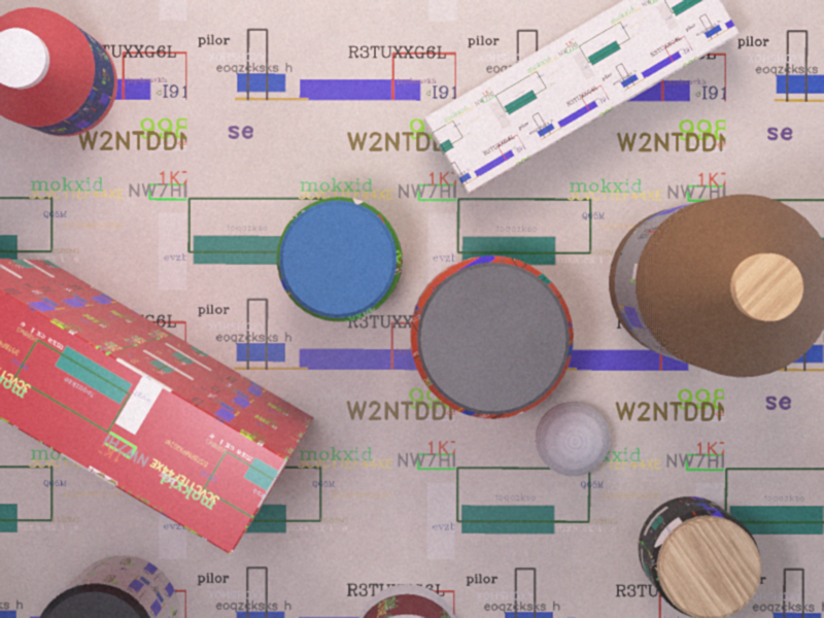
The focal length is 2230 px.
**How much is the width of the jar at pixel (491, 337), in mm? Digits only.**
88

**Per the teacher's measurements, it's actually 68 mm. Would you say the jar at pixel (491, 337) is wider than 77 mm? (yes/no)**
No

